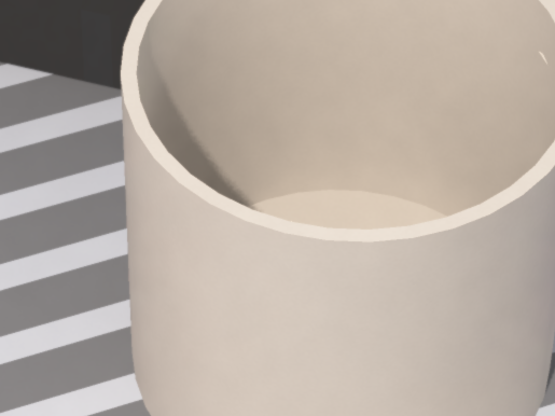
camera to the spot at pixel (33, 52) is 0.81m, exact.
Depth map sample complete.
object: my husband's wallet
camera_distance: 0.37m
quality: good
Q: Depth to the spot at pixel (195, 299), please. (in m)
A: ~0.67m
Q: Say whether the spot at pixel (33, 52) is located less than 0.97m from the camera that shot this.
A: Yes
